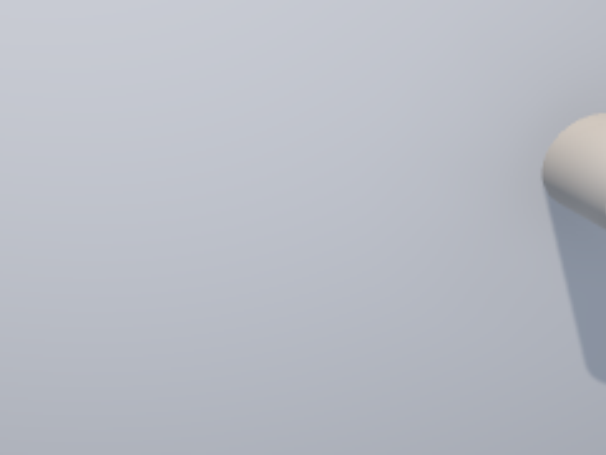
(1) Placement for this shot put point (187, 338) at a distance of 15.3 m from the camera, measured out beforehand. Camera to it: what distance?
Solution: About 15.3 cm, going by the photo. Is 15.3 m a typo?
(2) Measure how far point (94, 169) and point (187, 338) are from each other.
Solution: approx. 4.9 cm
